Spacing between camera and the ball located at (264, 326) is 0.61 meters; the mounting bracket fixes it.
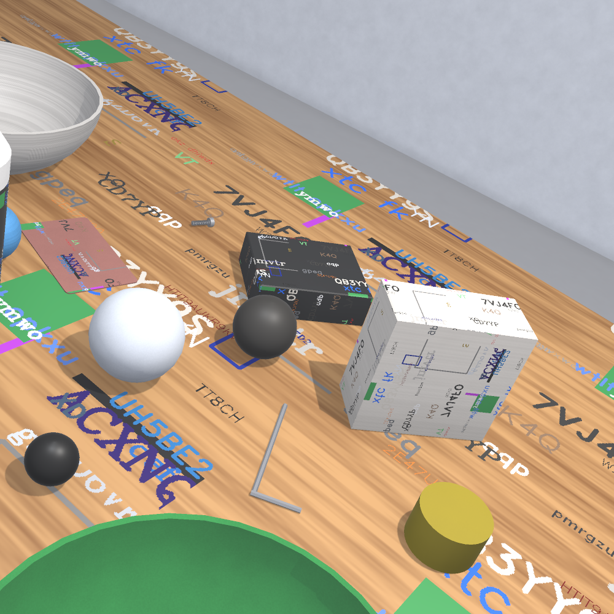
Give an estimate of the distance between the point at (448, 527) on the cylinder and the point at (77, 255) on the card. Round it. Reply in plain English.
It comes to 0.37 meters.
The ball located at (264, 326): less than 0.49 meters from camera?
No
